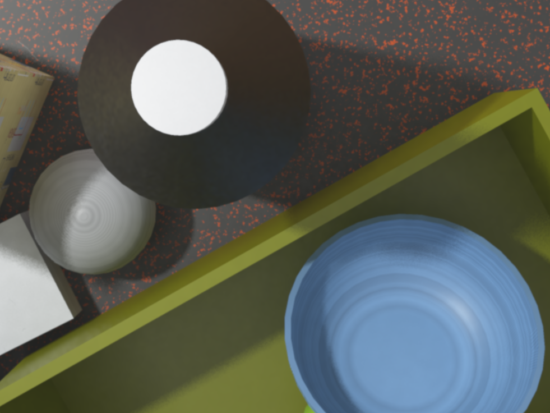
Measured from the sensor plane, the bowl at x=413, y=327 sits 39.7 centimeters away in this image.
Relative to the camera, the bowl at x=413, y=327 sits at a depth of 39.7 centimeters.
